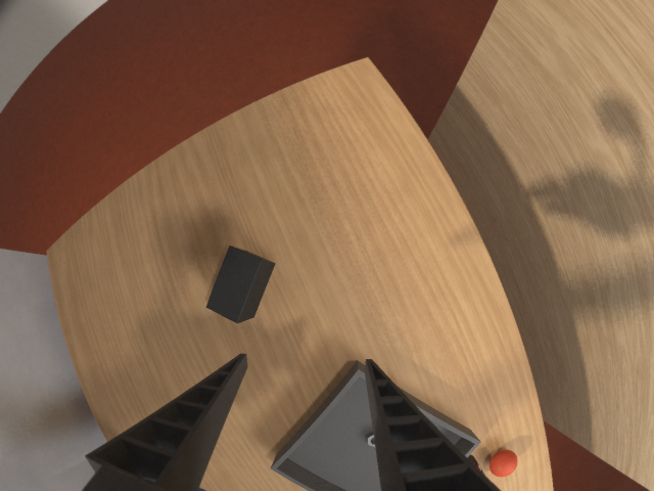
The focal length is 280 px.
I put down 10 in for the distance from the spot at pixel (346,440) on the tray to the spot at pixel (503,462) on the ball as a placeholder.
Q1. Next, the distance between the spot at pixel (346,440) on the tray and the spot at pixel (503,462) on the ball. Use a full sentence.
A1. A straight line from the spot at pixel (346,440) on the tray to the spot at pixel (503,462) on the ball would be 8.8 in long.

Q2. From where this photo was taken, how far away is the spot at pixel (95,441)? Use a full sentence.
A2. The scene depth at the spot at pixel (95,441) is 12.6 in.

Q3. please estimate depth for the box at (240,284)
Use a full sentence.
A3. The range from the camera to the box at (240,284) is 11 in.

